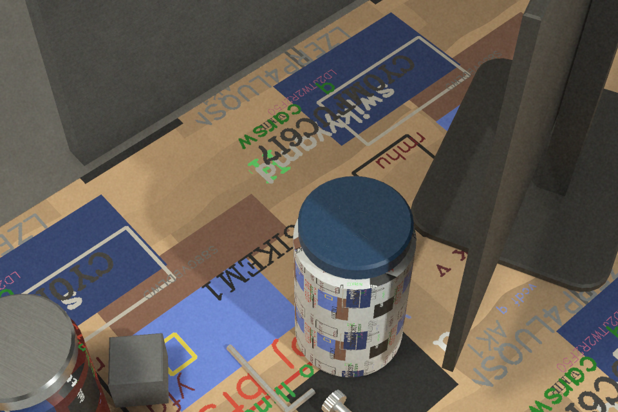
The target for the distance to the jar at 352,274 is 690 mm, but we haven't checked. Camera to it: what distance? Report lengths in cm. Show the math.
Real span ≈ 7.9 cm
Edges: (294, 276), (411, 276)
Span in pixels = 411 - 294 = 117 px
Focal length ≈ 1010 px
Distance = focal length * real span / span in pixels = 1010 * 7.9 / 117 = 68.2 cm
